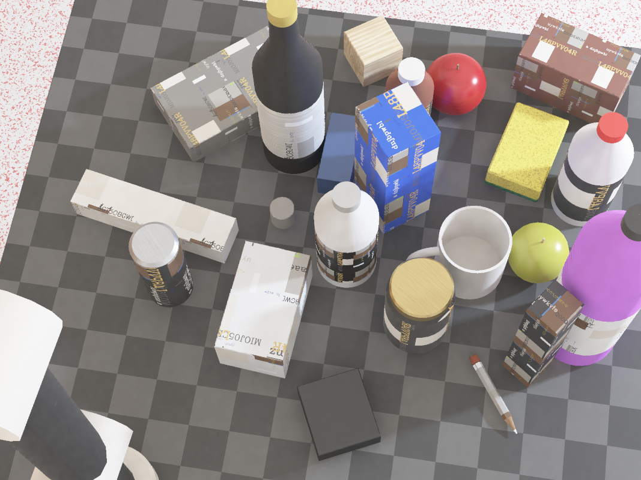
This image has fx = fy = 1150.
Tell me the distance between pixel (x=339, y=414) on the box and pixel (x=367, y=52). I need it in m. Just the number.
0.442
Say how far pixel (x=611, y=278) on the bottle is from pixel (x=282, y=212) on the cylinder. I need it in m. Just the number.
0.421
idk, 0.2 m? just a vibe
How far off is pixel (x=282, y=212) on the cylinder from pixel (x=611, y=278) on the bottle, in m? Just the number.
0.421
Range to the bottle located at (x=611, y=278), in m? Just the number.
1.07
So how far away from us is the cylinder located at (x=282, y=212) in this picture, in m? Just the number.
1.342
